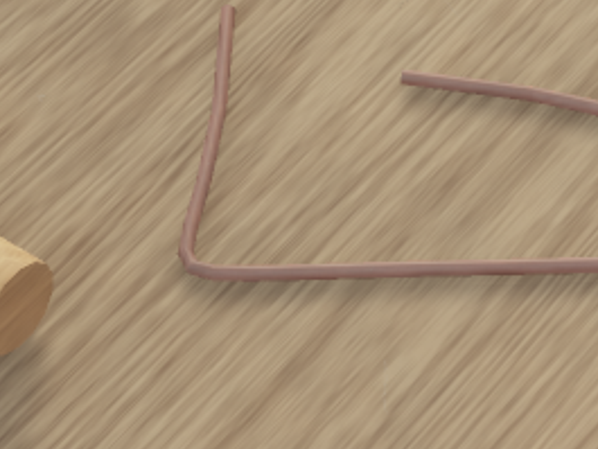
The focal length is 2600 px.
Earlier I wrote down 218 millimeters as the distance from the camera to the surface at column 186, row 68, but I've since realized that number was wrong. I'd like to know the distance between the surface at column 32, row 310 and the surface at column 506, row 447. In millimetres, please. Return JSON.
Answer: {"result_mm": 118}
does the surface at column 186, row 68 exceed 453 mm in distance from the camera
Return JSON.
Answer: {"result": true}
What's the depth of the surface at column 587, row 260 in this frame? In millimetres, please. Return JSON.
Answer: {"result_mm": 631}
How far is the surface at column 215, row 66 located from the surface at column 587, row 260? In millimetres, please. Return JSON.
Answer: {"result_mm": 116}
